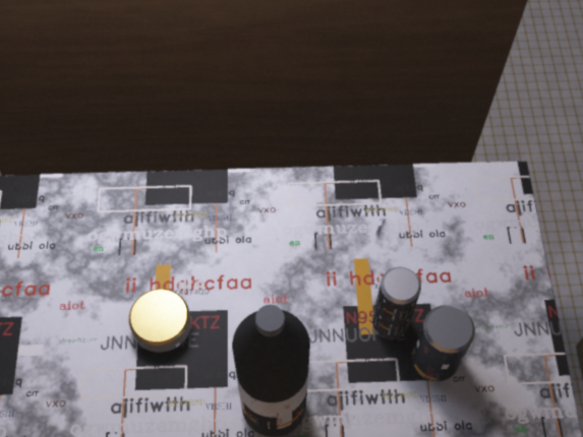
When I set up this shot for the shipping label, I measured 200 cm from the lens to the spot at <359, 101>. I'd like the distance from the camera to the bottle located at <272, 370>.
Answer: About 117.4 cm
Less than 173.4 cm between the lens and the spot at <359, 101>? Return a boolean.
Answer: False
